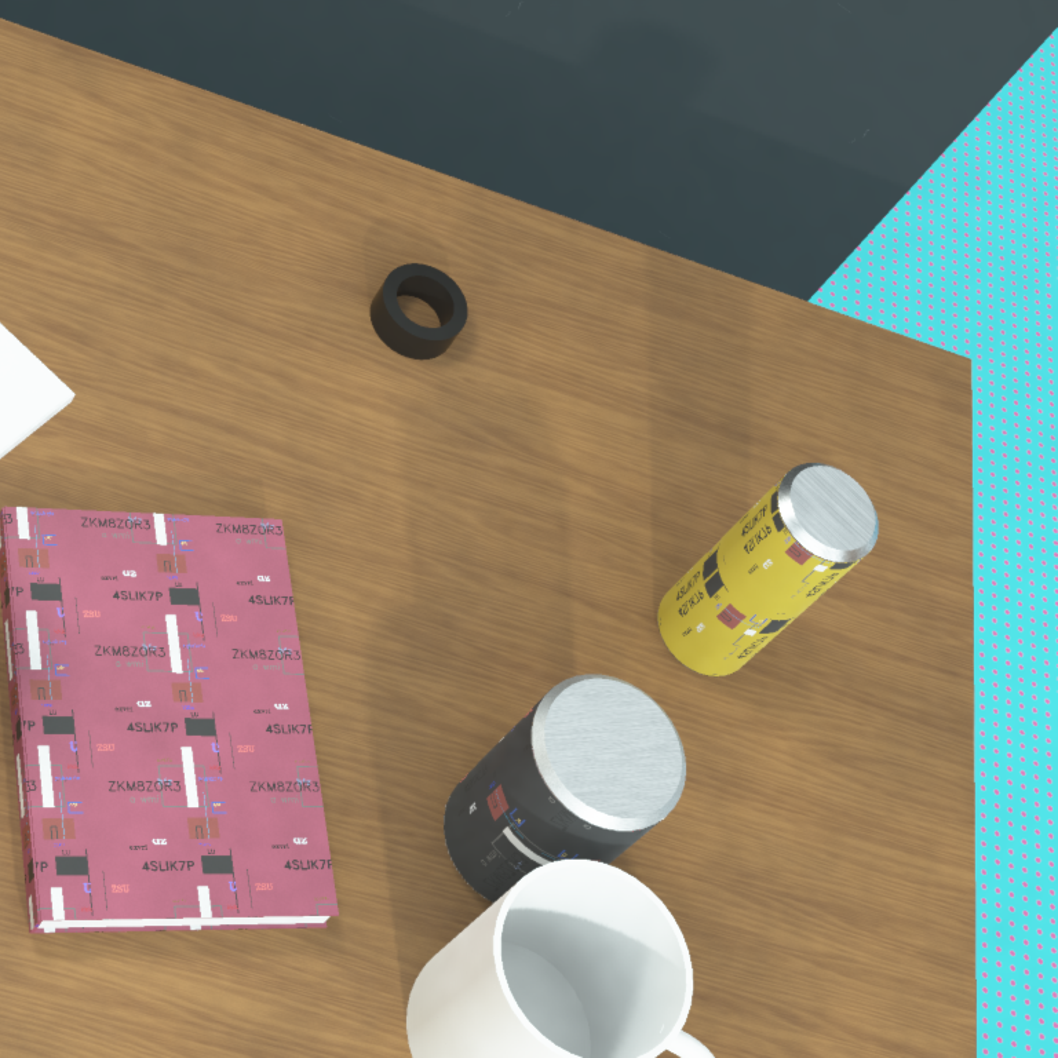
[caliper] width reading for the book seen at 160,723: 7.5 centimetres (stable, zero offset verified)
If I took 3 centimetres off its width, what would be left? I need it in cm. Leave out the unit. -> 4.5
